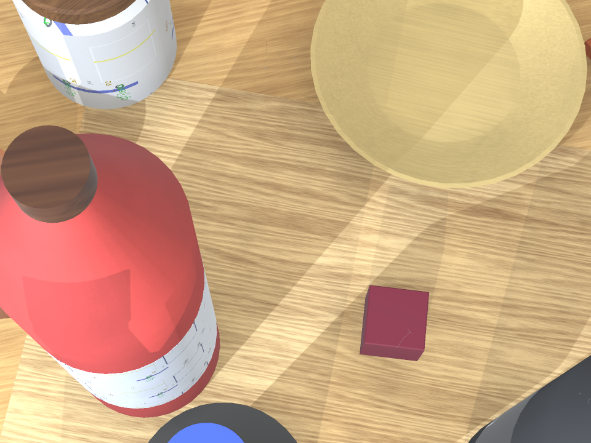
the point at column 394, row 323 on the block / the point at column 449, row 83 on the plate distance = 17.5 cm
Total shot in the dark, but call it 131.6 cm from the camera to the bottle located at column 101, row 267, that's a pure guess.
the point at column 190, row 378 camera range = 59.5 cm
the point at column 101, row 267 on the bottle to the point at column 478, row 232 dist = 34.1 cm
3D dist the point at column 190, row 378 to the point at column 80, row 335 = 17.5 cm
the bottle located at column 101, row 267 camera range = 40.4 cm
